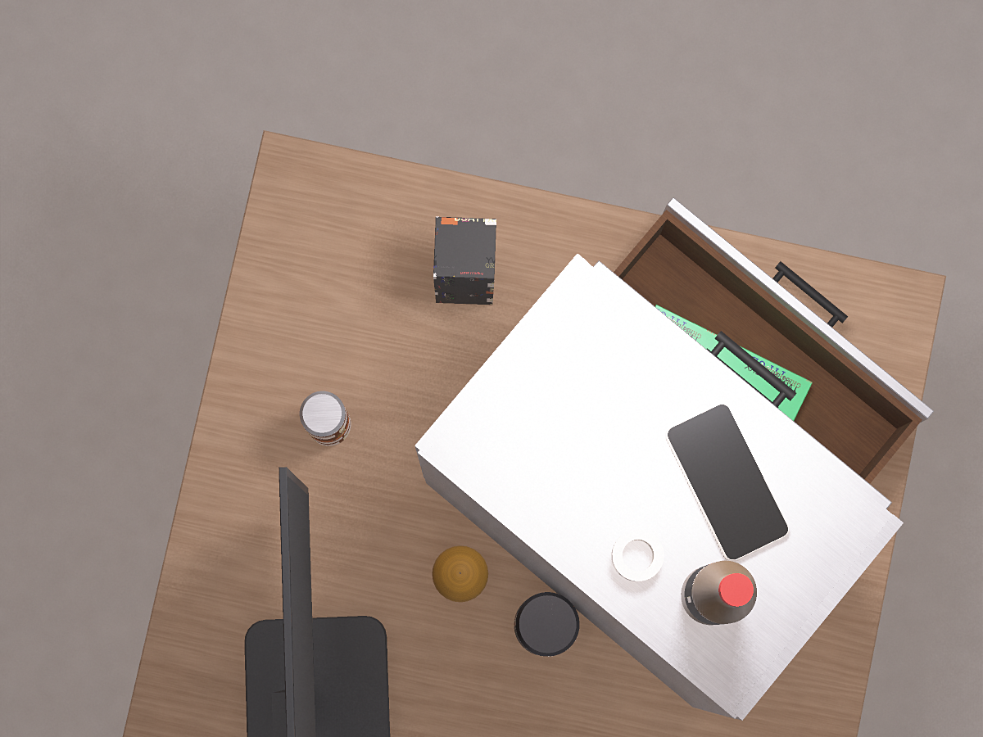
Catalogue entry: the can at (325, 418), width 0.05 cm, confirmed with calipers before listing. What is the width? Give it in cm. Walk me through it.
0.05 cm can't be right, so I'll go by the picture.
Depth ≈ 263.4 cm
Edge pixels: (306, 431), (344, 406)
Span in pixels = √((344 − 306)² + (431 − 406)²) = 45 px
Focal length ≈ 2280 px
Physical span = depth × span in pixels / focal length = 263.4 × 45 / 2280 = 5.2 cm
